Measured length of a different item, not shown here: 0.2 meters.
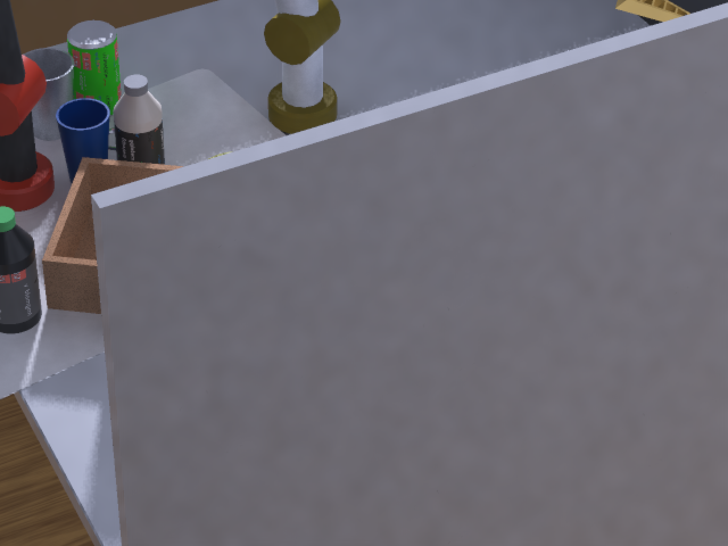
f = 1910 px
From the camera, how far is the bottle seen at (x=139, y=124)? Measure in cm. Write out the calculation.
Real size ≈ 11.3 cm
Edges: (135, 75), (140, 161)
Apparent size = sqrt((140 - 135)^2 + (161 - 75)^2) = 86 px
Depth = focal length * real size / apparent size = 1910 * 11.3 / 86 = 251.0 cm
